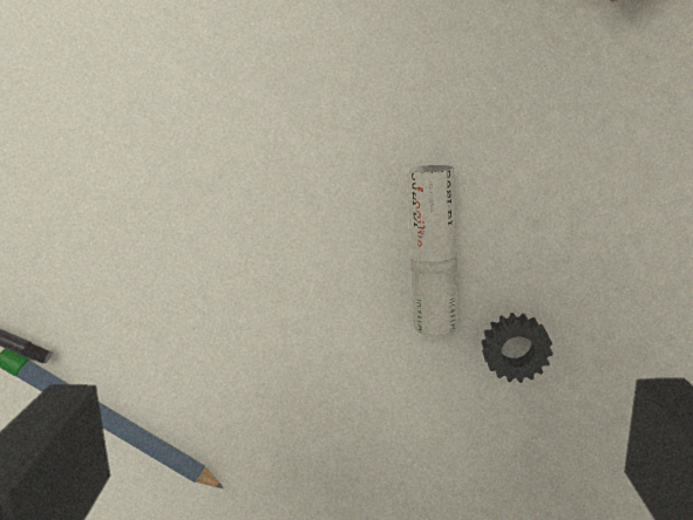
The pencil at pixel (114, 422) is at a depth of 28.5 cm.
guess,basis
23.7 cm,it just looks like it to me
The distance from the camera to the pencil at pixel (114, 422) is 28.5 cm.
